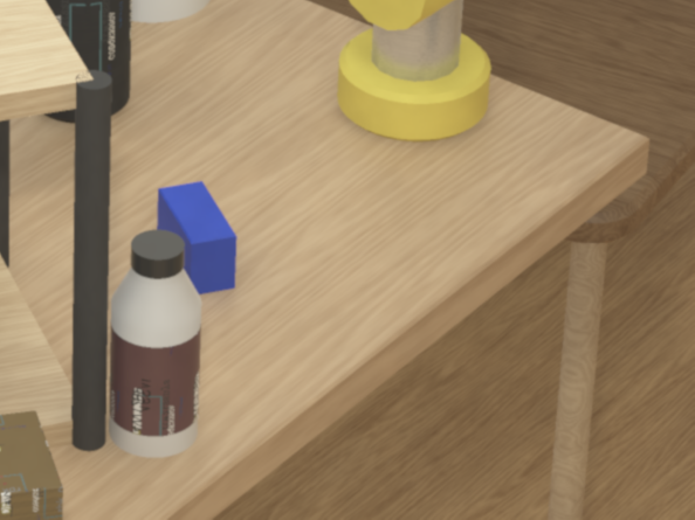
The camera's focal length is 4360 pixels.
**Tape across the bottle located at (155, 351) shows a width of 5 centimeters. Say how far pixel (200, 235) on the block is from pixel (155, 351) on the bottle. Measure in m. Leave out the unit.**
0.17

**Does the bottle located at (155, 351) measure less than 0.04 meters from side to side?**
no

